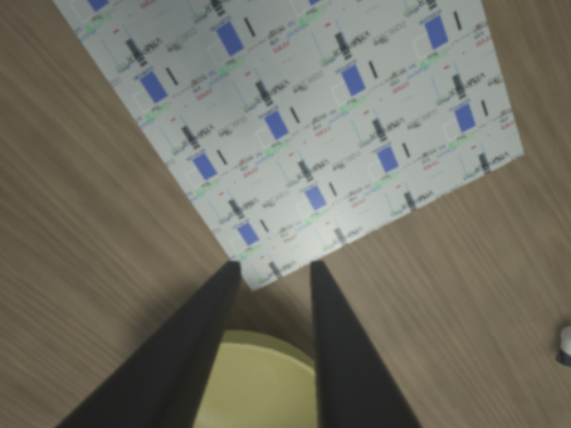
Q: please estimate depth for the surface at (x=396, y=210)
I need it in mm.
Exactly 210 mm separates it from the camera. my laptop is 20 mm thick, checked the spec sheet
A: 210 mm
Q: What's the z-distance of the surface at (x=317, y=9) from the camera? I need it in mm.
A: 176 mm
